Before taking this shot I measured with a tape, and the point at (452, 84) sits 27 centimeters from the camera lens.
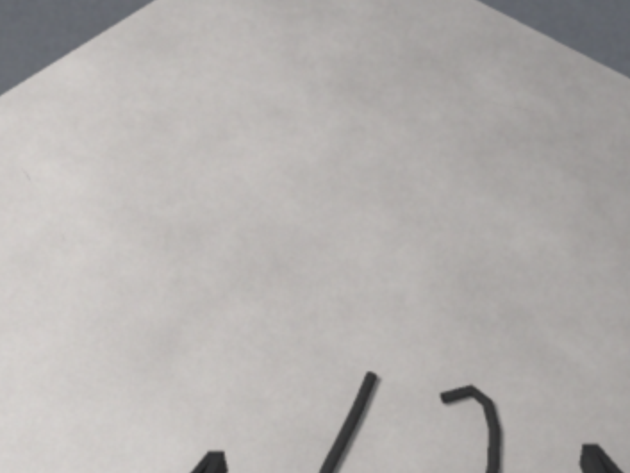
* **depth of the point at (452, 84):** 27 centimeters.
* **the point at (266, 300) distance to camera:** 19 centimeters.
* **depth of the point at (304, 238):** 21 centimeters.
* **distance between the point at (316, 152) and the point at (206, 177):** 5 centimeters.
